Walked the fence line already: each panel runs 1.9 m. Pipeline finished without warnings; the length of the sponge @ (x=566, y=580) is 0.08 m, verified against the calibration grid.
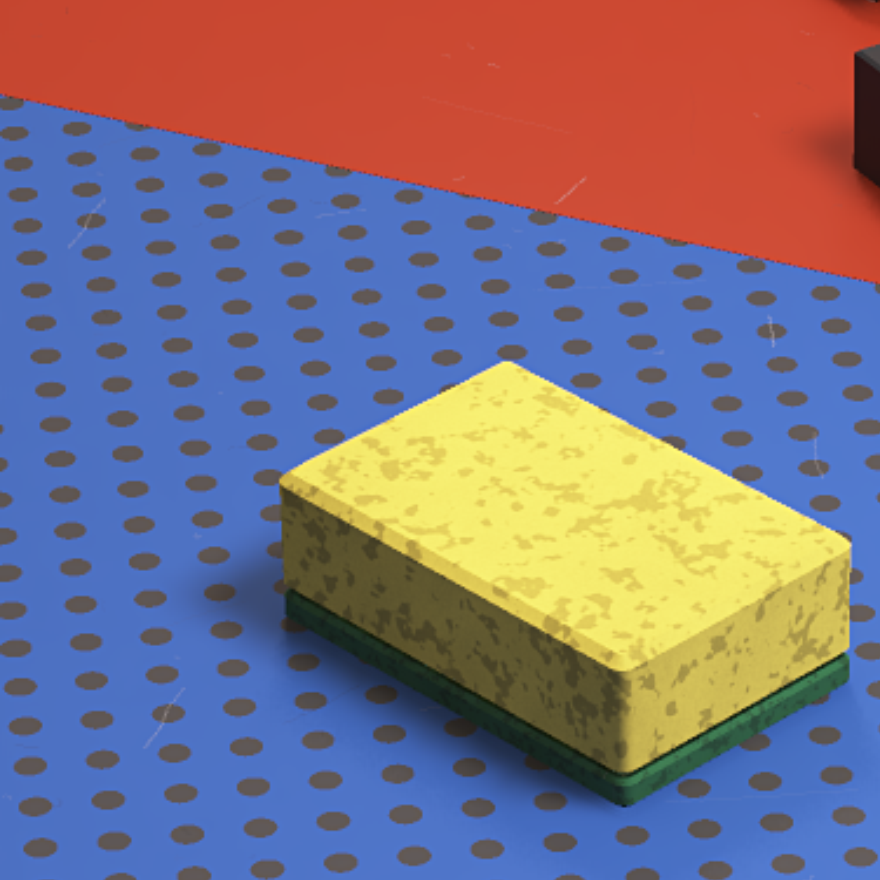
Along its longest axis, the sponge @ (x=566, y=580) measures 0.08 m.
